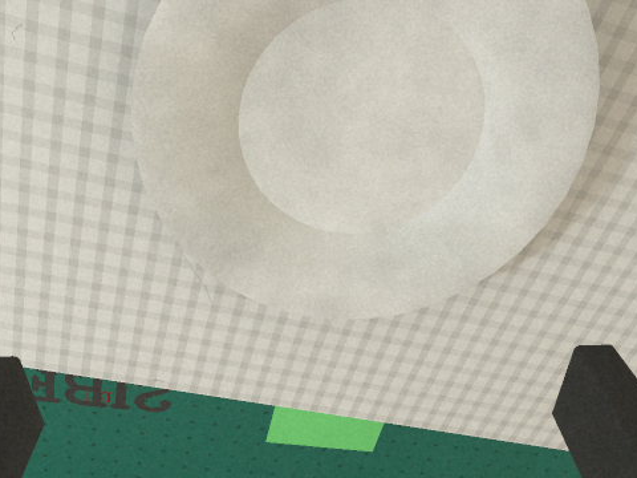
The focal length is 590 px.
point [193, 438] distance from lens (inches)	11.6
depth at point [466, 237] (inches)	8.9
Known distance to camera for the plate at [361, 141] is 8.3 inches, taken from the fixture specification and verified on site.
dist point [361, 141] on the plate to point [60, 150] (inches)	4.2
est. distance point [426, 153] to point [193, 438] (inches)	7.3
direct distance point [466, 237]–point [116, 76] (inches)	5.5
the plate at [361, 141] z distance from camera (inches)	8.3
